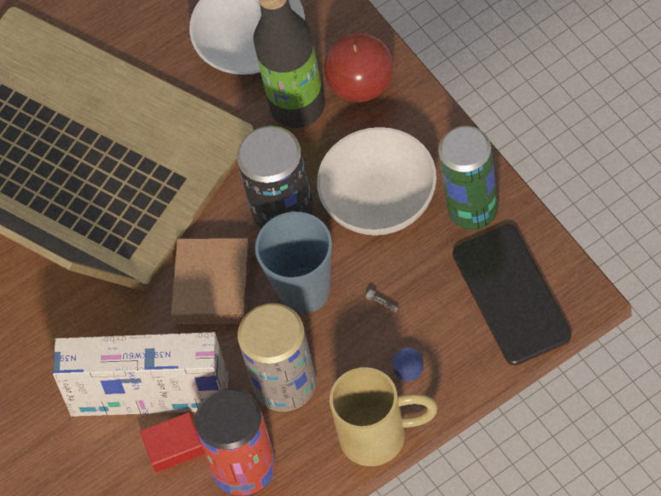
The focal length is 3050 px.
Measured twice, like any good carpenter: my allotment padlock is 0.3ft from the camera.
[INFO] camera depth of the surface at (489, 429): 13.3ft
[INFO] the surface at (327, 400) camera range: 10.2ft
